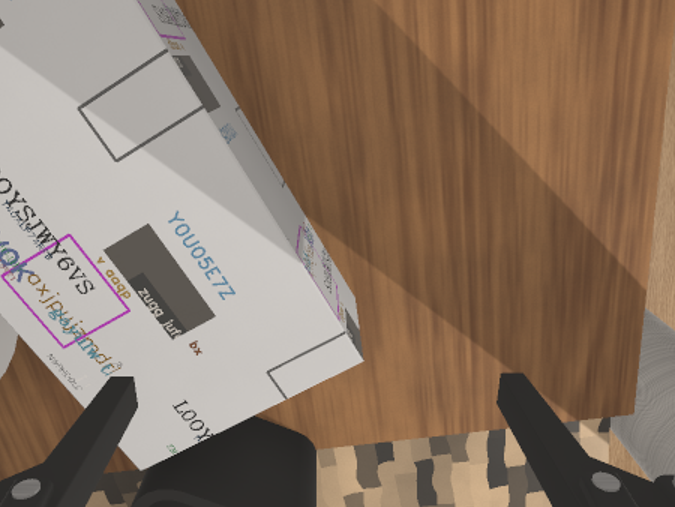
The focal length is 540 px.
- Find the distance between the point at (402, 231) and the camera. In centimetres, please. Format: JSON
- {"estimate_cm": 27}
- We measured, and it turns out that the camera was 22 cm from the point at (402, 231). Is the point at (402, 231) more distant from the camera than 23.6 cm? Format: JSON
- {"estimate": false}
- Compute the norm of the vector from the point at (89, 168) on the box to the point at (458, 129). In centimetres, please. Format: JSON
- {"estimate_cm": 12.9}
